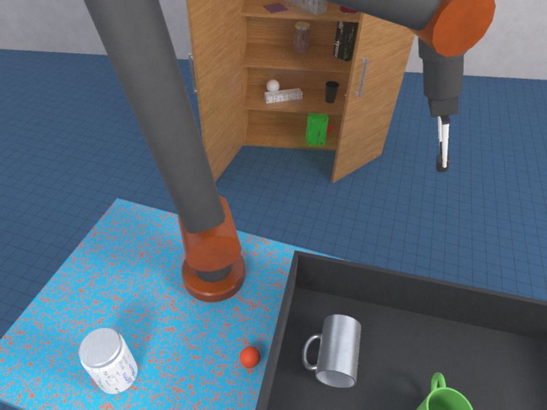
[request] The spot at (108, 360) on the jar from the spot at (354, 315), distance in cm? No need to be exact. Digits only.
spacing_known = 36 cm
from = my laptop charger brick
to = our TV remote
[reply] 48
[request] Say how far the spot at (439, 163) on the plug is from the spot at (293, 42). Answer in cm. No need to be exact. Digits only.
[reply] 139
